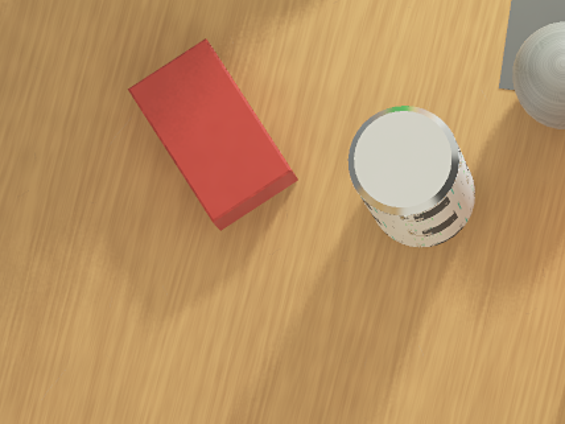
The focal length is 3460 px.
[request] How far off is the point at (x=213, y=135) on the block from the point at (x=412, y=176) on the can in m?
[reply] 0.17
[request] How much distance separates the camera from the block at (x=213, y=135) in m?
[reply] 2.15
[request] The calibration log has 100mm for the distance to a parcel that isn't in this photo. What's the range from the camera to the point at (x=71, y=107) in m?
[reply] 2.2
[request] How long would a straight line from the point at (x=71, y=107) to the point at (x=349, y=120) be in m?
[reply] 0.18
